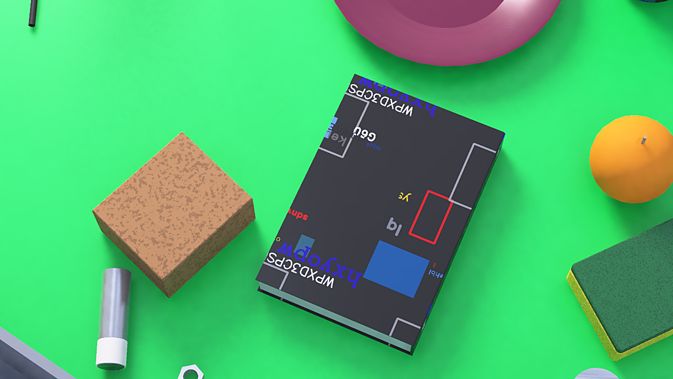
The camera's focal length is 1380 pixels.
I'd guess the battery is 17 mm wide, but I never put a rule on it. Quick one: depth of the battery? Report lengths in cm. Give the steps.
Physical size ≈ 2.1 cm
Endpoints: (98, 318), (128, 320)
Size in the image = √((128 - 98)² + (320 - 318)²) = 30 px
Depth = focal length × physical size / size in the image = 1380 × 2.1 / 30 = 96.6 cm
